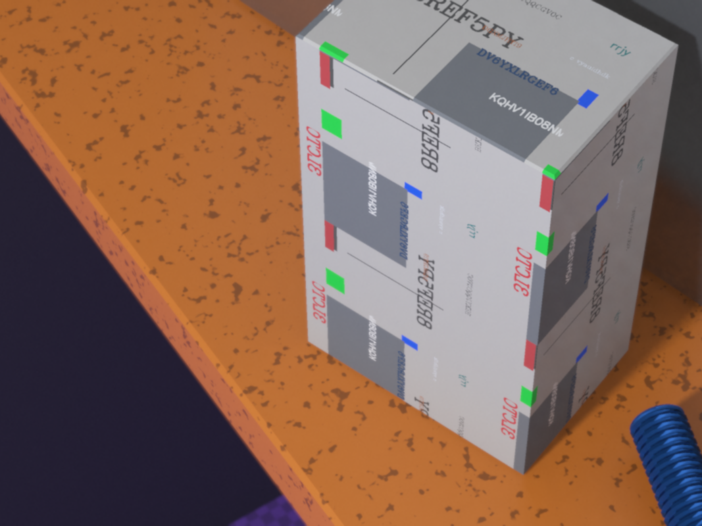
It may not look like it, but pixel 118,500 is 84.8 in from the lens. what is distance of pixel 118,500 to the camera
84.8 in

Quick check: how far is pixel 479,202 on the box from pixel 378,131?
2 in

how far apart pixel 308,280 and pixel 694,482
7.9 in

